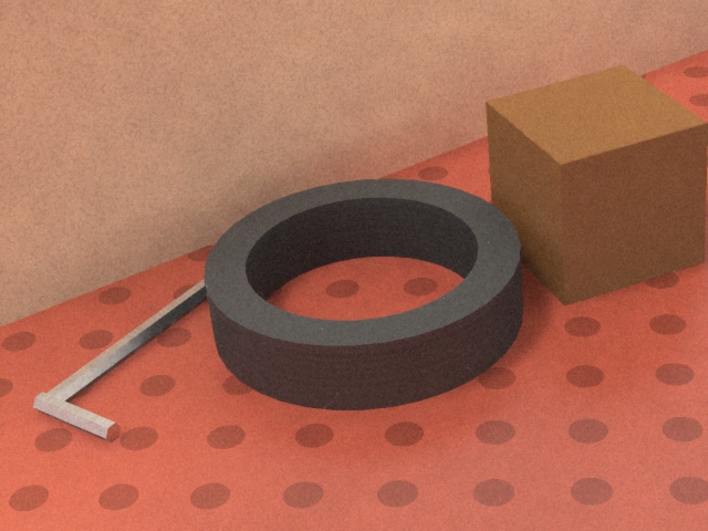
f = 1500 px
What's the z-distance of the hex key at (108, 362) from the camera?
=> About 485 mm
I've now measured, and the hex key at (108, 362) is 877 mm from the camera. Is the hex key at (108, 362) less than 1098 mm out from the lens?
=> Yes
